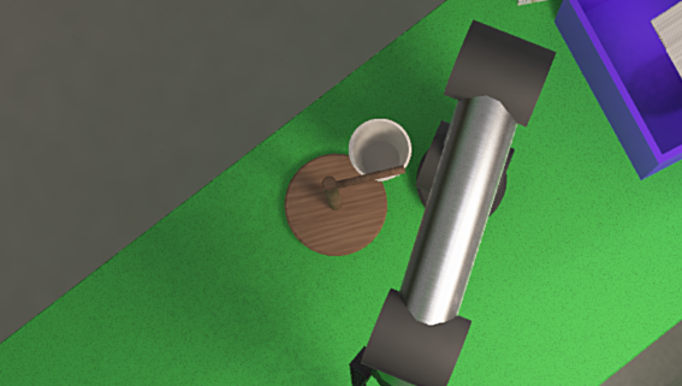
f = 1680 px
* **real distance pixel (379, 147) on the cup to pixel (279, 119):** 0.8 m.
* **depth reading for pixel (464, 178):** 2 m.
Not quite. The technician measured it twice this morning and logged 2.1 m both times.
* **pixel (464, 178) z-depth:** 2.1 m.
